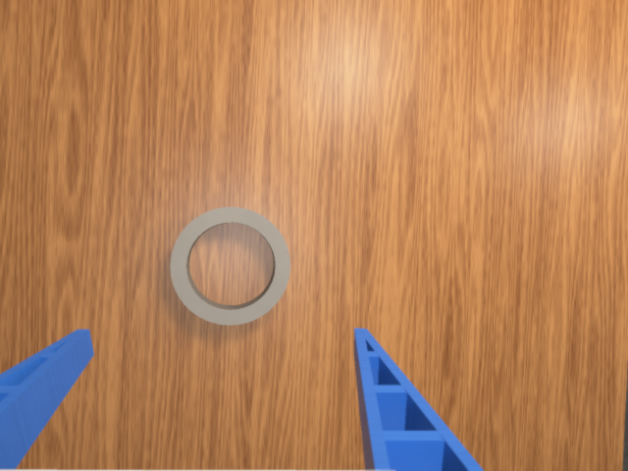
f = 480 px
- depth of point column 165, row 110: 0.425 m.
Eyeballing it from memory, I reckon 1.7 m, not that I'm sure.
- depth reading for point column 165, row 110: 0.425 m.
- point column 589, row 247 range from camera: 0.49 m.
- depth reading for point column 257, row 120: 0.437 m.
